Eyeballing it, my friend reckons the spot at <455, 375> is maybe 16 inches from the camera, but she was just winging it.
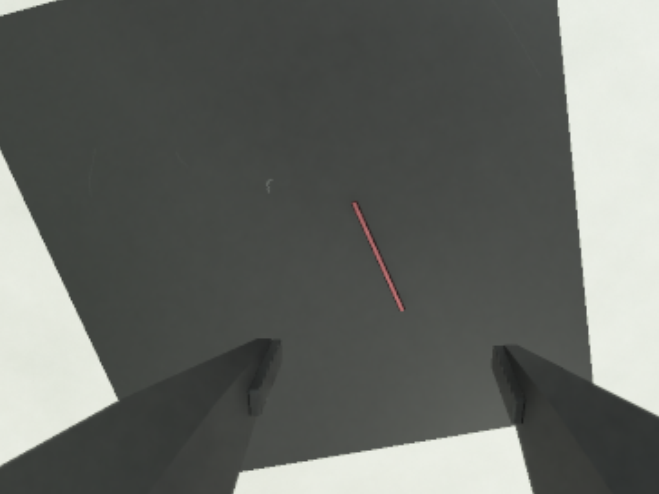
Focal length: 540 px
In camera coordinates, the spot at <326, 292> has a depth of 11.4 inches.
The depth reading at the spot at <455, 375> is 11.7 inches.
